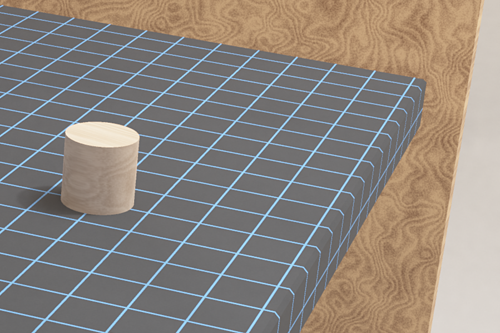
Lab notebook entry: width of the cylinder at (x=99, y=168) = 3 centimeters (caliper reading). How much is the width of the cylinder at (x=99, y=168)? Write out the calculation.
True size = 3.0 cm (given)
Answer: 3.0 cm
